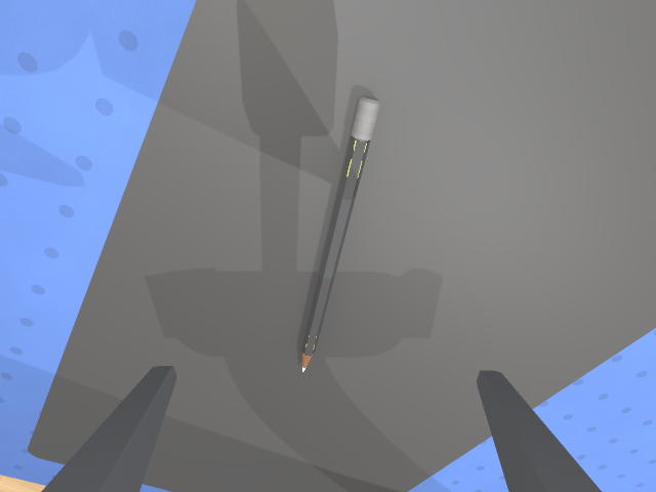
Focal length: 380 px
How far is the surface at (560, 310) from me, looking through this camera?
about 194 mm
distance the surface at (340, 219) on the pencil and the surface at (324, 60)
about 59 mm
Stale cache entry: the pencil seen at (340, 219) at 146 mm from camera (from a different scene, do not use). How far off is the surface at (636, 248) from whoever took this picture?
about 174 mm
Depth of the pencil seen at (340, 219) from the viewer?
about 155 mm
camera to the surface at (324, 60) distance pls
about 129 mm
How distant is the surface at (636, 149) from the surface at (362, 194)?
about 108 mm
